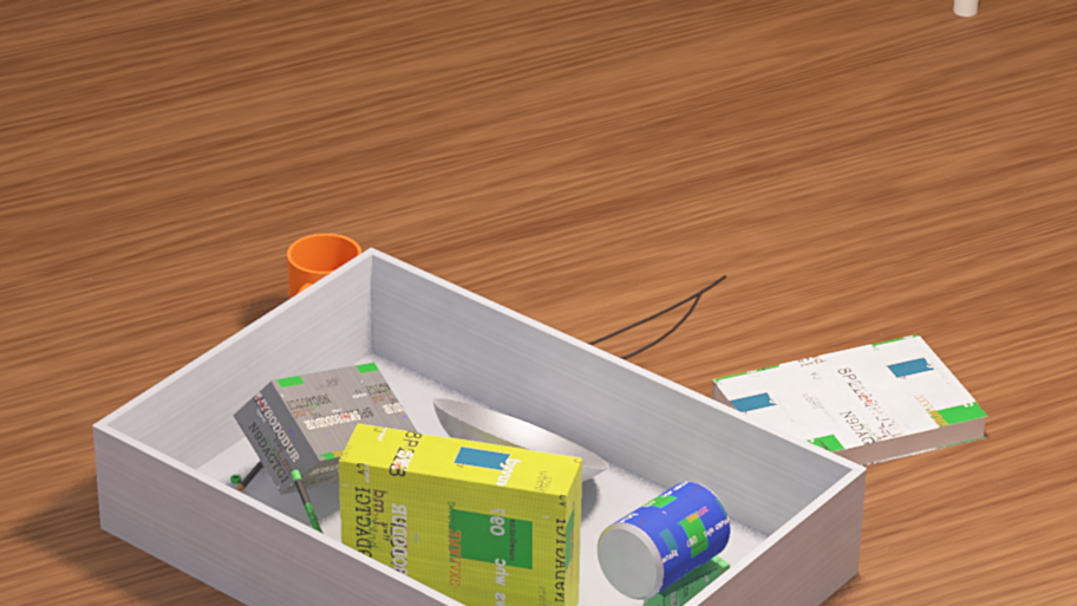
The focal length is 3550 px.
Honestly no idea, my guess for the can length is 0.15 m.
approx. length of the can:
0.13 m
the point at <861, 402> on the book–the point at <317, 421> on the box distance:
0.56 m
